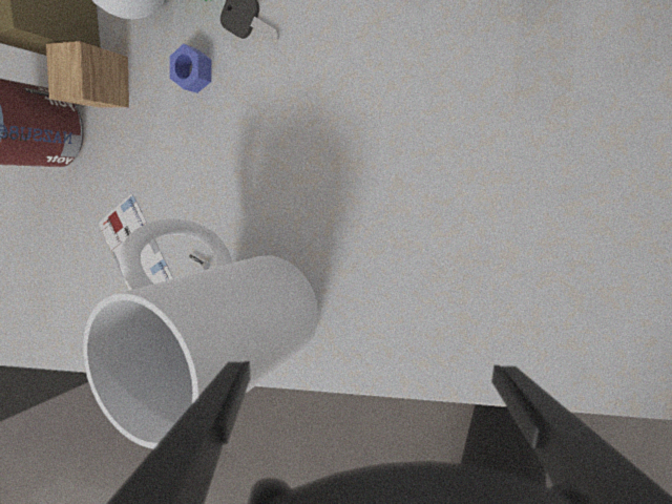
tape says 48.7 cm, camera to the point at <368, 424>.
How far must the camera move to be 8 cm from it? It works out to 40.7 cm.
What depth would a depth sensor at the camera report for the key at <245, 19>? 20.1 cm.
